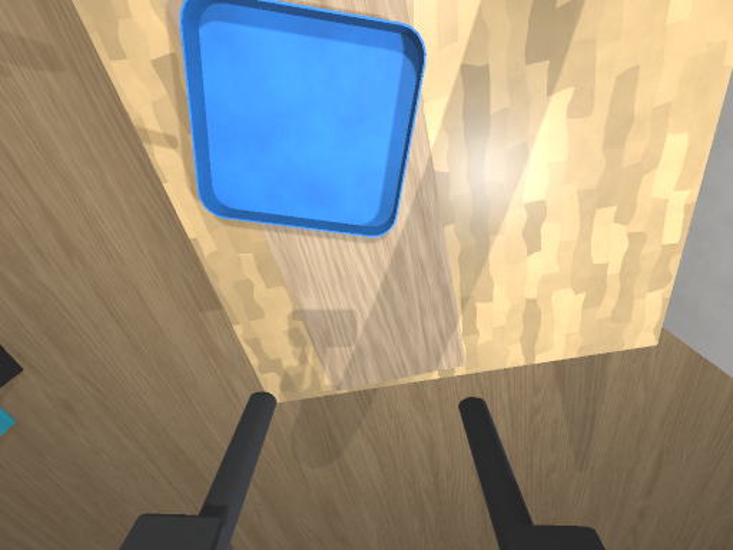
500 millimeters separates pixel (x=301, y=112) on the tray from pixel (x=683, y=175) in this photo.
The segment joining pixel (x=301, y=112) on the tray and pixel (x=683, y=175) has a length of 500 millimeters.
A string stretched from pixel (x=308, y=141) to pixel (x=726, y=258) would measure 614 millimeters.
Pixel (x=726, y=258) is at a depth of 460 millimeters.
